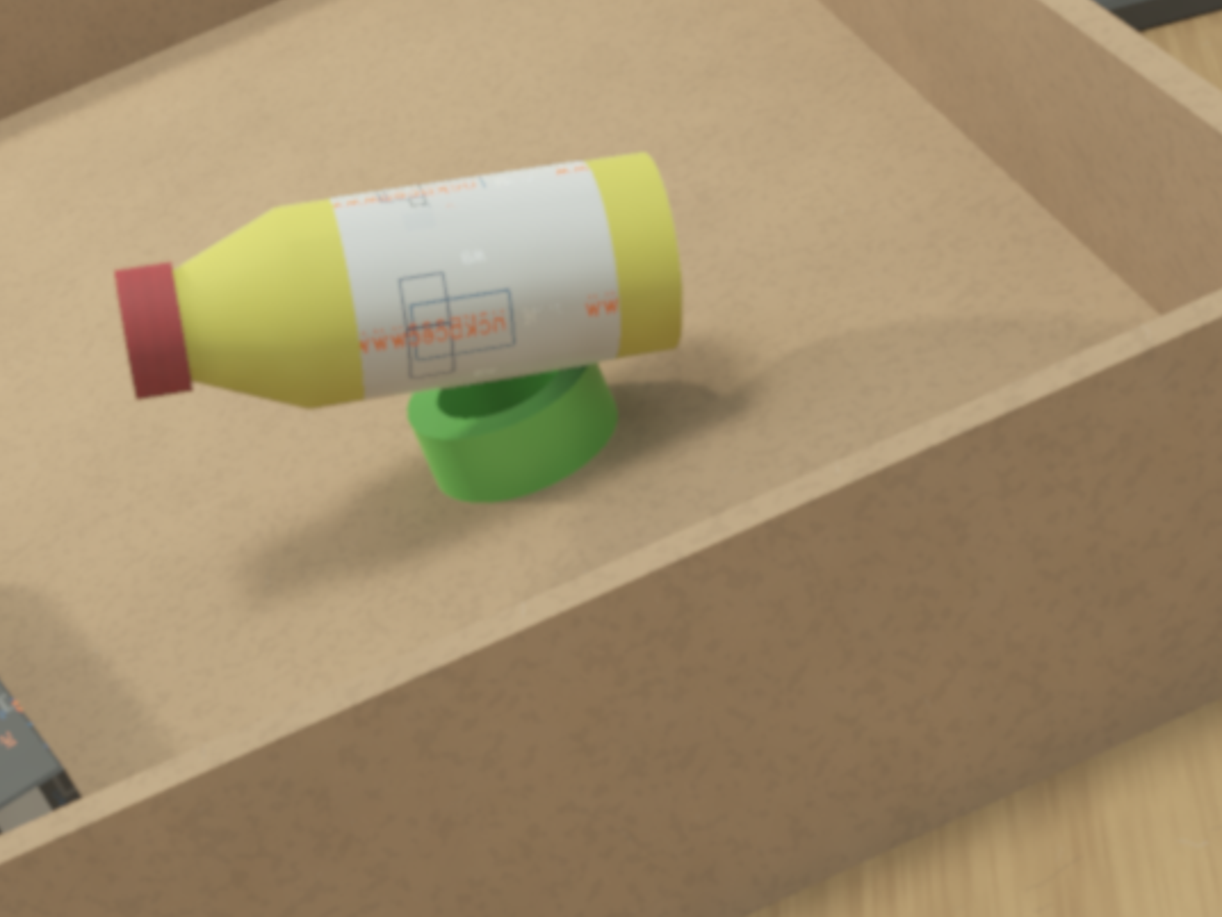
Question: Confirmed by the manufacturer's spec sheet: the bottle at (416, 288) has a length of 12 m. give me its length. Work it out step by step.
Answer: 12 m can't be right, so I'll go by the picture.
Distance ≈ 54.1 cm
Endpoints: (123, 335), (675, 247)
Size in the image = sqrt((675 - 123)^2 + (335 - 247)^2) = 559 px
Focal length ≈ 2420 px
True size = distance * size in the image / focal length = 54.1 * 559 / 2420 = 12.5 cm
